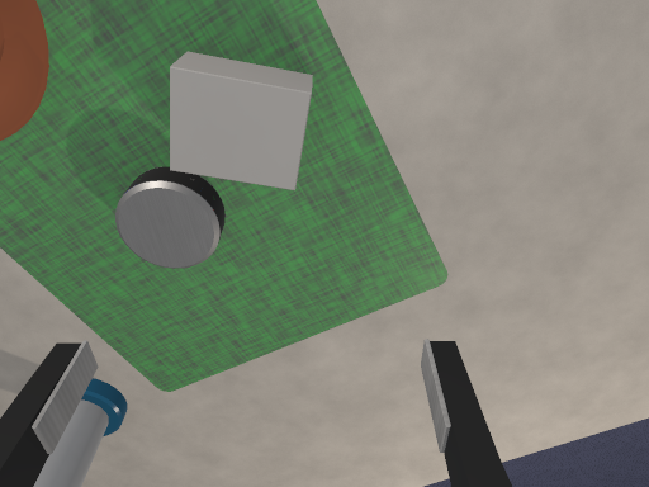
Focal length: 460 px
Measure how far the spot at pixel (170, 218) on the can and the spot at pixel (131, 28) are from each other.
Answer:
0.141 m
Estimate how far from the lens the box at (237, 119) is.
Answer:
0.317 m
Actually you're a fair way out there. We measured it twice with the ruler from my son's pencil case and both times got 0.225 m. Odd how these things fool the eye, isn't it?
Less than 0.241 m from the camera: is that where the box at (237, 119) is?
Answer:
yes
